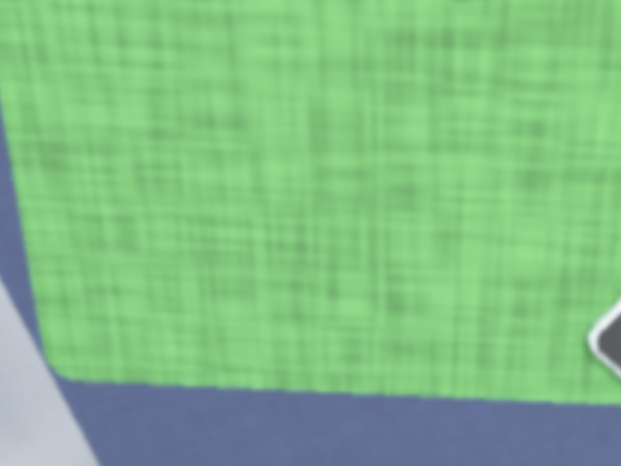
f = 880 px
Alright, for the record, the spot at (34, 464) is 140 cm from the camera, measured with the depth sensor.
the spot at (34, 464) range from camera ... 140 cm
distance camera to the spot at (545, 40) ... 34.5 cm
